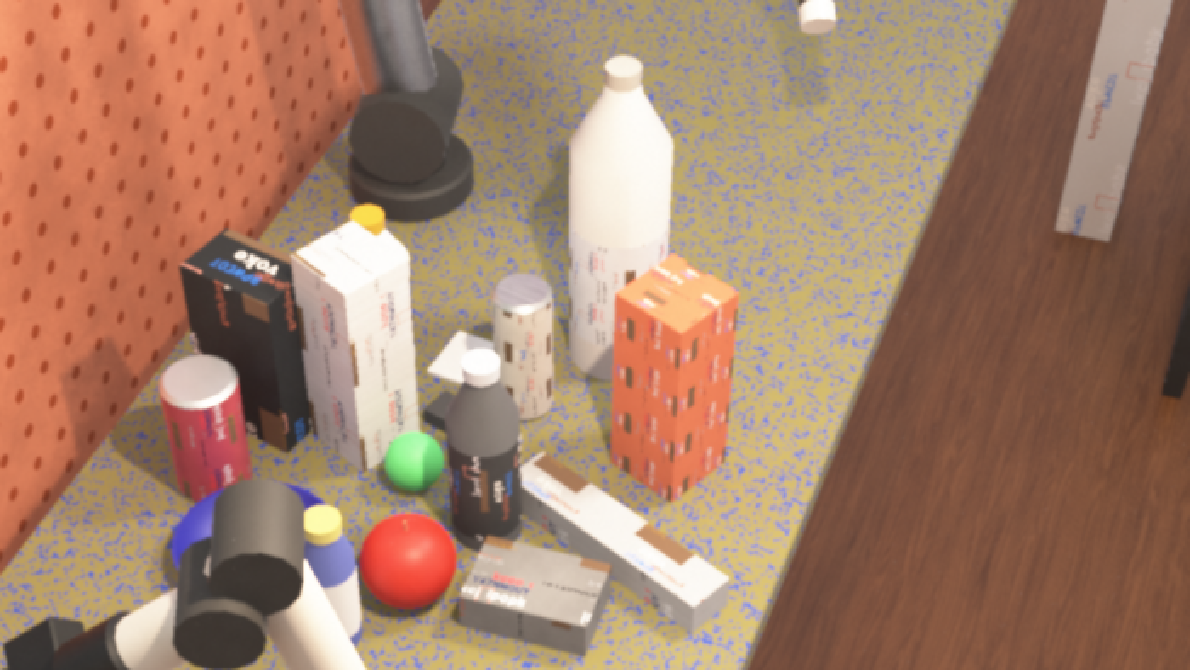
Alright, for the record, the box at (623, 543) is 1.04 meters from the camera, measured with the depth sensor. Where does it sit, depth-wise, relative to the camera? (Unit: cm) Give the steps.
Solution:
Distance = 104.0 cm (your figure)
No estimate is needed, so the answer is 104.0 cm.
